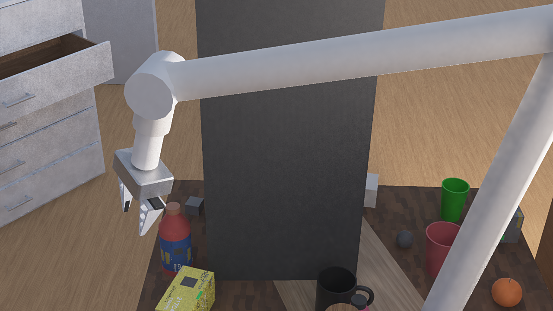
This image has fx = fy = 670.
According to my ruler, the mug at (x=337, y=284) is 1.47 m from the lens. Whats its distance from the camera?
1.47 m
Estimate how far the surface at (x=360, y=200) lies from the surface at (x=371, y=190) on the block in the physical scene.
0.33 m
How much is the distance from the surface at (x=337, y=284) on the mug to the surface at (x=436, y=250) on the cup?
0.23 m
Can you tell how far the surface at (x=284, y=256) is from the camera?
1.49 m
